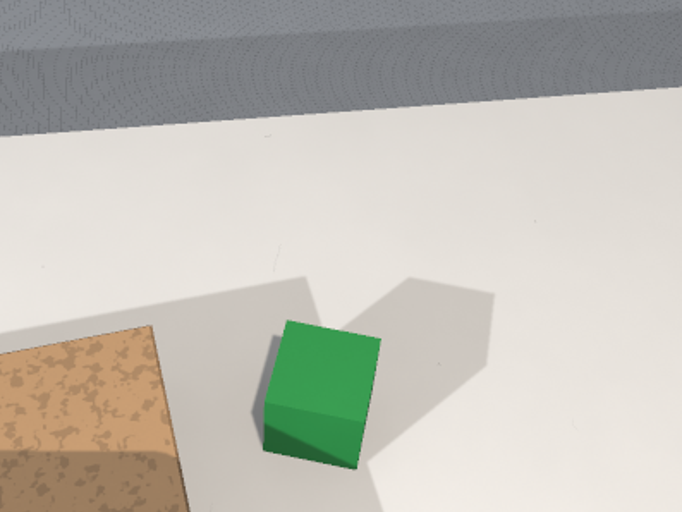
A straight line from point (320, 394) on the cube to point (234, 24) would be 65.3 in long.
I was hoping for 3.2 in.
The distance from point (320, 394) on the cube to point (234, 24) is 65.3 in.
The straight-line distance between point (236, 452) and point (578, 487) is 3.9 in.
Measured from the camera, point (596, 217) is 14.5 in away.
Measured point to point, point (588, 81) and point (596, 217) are 60.5 in apart.
